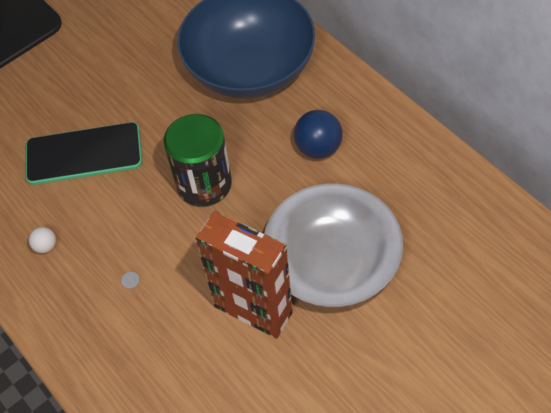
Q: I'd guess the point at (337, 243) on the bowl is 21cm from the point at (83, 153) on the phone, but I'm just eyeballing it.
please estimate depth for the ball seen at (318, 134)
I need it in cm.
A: 107.4 centimeters.
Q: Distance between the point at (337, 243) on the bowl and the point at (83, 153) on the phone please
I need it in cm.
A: 37.1 centimeters.
